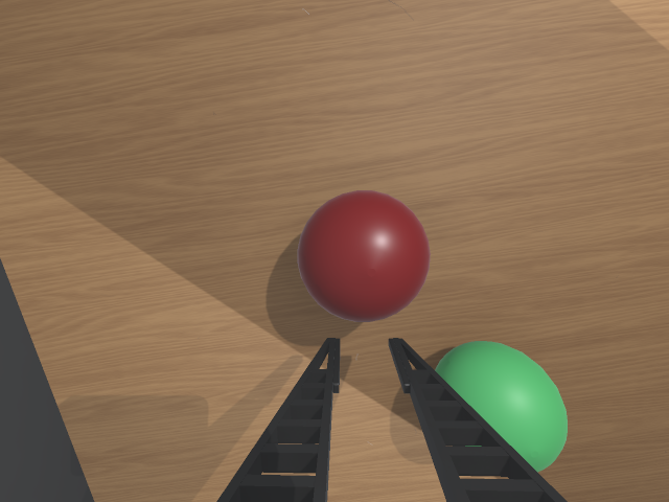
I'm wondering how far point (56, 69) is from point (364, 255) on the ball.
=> ~0.2 meters
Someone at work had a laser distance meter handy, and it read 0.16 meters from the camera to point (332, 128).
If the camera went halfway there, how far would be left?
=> 0.08 meters
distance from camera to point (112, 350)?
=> ~0.18 meters
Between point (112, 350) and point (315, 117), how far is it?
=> ~0.2 meters
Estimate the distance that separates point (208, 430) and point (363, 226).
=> ~0.2 meters
